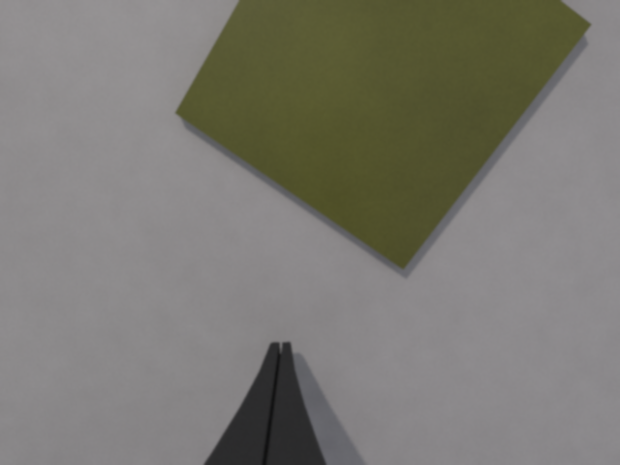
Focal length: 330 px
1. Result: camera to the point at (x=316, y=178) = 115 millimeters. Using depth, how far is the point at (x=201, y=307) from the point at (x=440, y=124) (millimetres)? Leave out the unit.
109
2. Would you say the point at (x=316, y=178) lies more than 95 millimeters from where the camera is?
Yes
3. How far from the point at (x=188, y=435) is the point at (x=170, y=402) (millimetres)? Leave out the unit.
16
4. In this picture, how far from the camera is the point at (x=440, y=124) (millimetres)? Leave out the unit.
110
